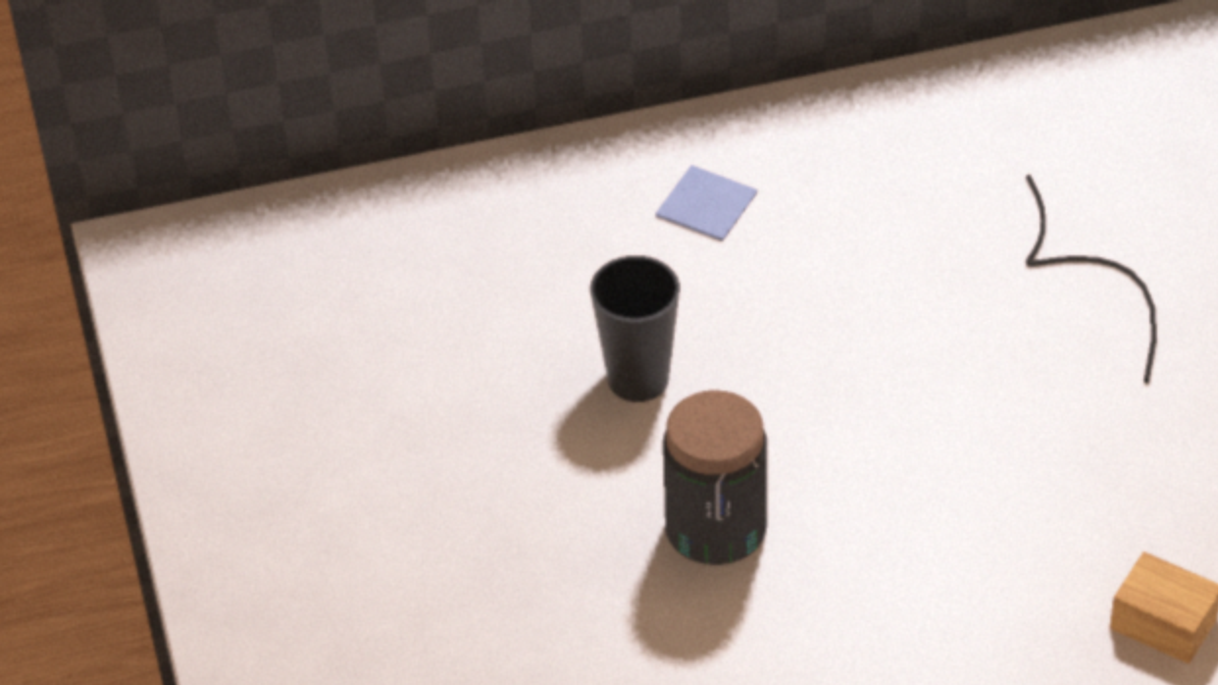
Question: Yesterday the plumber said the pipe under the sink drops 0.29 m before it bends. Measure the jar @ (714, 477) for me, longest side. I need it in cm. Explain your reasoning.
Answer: Depth ≈ 248.0 cm
Edges: (715, 391), (715, 564)
Size in the image = 564 − 391 = 173 px
Focal length ≈ 3460 px
Real size = depth × size in the image ÷ focal length = 248.0 × 173 ÷ 3460 = 12.4 cm
